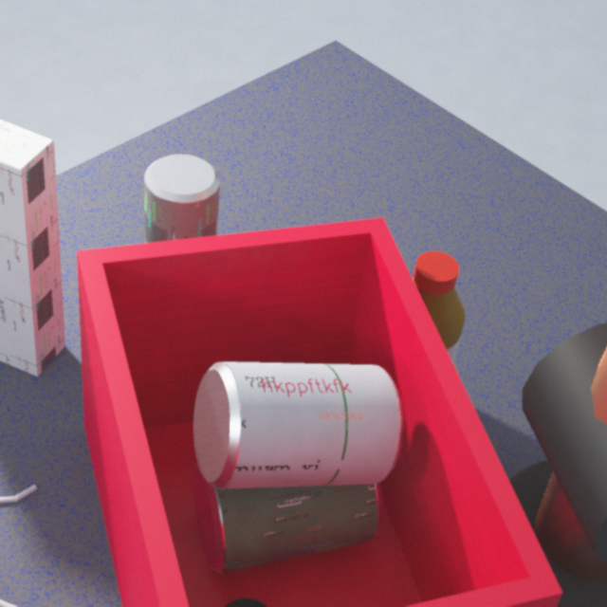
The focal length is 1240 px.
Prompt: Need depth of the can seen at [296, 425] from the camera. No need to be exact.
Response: 71 cm

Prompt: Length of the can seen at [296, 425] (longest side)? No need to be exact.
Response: 13 cm

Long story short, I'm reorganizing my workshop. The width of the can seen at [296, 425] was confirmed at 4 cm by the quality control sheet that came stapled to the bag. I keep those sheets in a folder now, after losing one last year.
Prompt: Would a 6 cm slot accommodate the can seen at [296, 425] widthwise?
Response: yes

